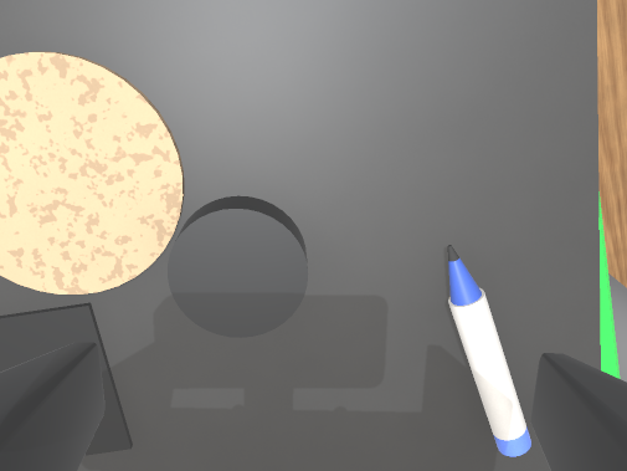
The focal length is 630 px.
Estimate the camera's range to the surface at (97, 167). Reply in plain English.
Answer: That's 228 millimeters.
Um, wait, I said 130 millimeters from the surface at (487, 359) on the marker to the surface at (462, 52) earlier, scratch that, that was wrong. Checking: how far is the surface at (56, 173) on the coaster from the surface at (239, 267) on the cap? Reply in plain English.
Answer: 75 millimeters
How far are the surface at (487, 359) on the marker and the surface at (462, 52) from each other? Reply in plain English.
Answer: It's about 119 millimeters.
